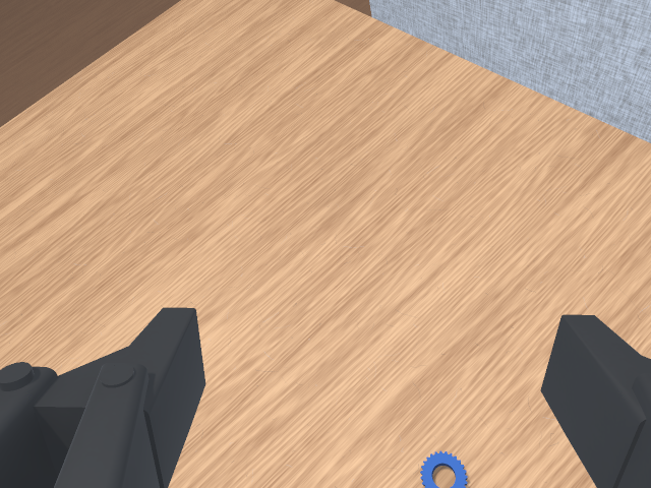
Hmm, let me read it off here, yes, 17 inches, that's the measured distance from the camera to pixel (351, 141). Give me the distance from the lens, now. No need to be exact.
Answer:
According to the information above, 17 inches.
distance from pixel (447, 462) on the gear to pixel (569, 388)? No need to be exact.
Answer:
Straight line: 8 inches.
